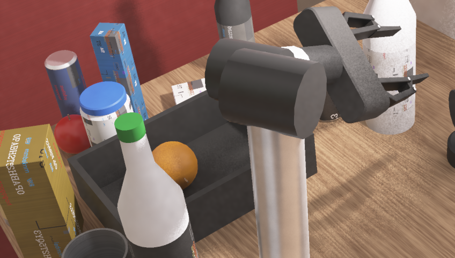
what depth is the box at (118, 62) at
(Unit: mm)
1197 mm
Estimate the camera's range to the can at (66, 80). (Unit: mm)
1251 mm
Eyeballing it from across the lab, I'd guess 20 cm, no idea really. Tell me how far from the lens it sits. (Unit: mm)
1251 mm
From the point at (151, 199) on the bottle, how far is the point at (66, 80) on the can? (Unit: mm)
463 mm
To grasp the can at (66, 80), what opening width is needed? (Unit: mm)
51 mm
